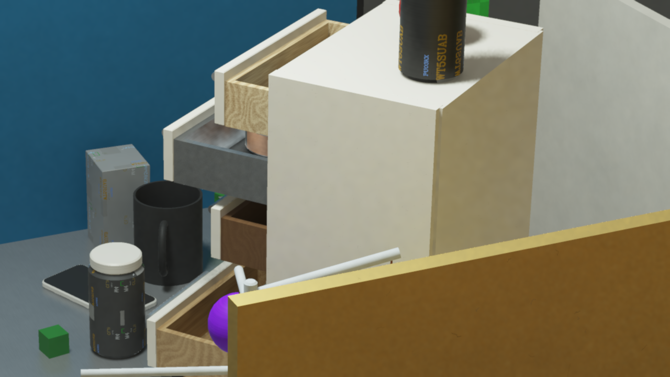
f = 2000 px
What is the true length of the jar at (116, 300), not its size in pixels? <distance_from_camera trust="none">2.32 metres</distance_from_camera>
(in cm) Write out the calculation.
Distance ≈ 244.7 cm
Opposite edges: (115, 242), (118, 358)
Size in pixels = √((118 - 115)² + (358 - 242)²) = 116 px
Real size = distance · size in pixels / focal length = 244.7 · 116 / 2000 = 14.2 cm
